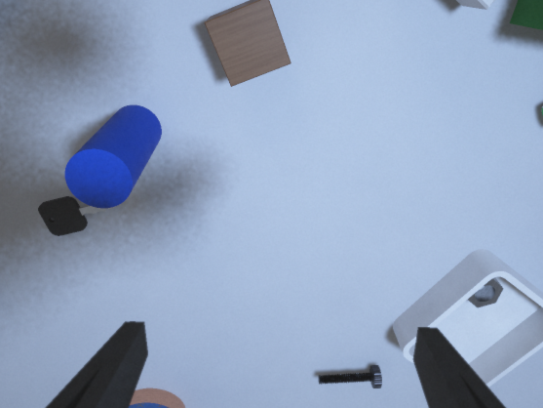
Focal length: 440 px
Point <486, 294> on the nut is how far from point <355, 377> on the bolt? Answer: They're about 5.2 in apart.
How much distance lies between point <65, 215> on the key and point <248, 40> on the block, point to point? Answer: Looks like 7.1 in.
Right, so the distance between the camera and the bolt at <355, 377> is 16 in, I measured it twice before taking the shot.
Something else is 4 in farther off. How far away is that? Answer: That would be 20 in.
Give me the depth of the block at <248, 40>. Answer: The depth is 9.5 in.
